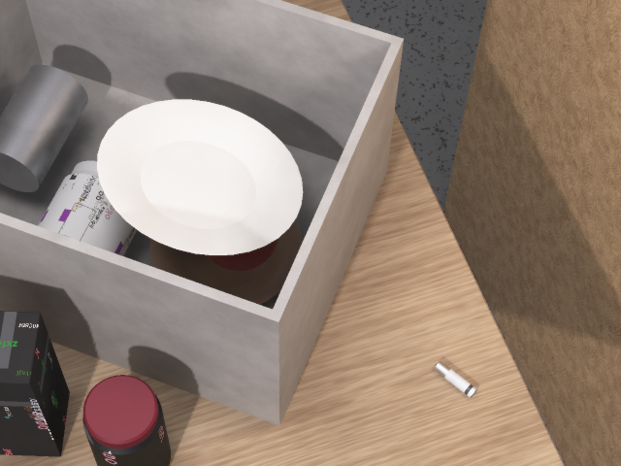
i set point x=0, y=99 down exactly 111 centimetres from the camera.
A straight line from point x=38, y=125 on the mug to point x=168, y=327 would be 23 centimetres long.
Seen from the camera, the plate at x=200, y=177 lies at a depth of 99 centimetres.
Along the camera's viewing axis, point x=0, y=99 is 111 centimetres out.
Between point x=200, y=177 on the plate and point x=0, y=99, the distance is 23 centimetres.
